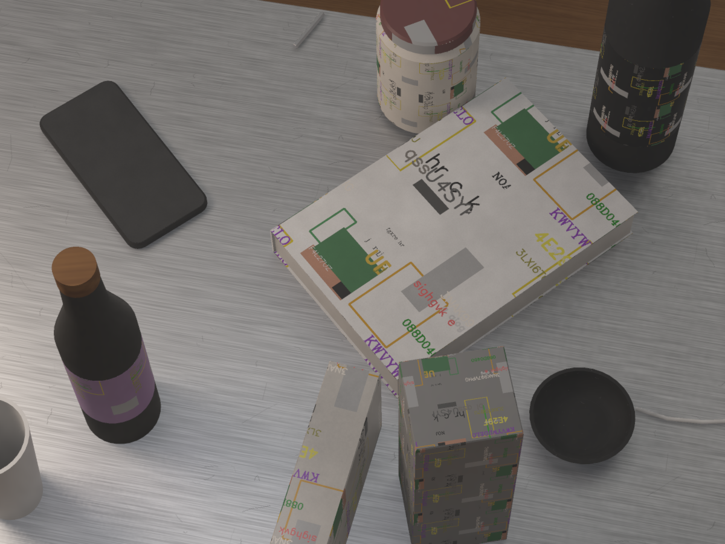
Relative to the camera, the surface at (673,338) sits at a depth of 1.4 metres.
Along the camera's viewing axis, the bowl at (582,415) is 1.3 metres out.
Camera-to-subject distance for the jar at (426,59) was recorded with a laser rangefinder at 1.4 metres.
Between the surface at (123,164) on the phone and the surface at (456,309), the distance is 0.3 metres.
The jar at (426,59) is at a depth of 1.4 metres.
